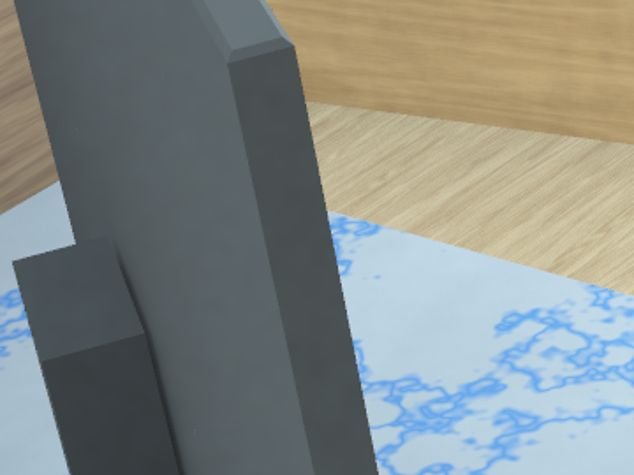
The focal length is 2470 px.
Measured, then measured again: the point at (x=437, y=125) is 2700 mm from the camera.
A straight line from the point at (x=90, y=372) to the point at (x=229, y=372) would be 168 mm long.
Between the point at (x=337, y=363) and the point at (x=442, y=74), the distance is 2425 mm.
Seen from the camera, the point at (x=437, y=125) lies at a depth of 2700 mm.
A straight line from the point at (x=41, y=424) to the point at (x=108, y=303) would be 458 mm long.
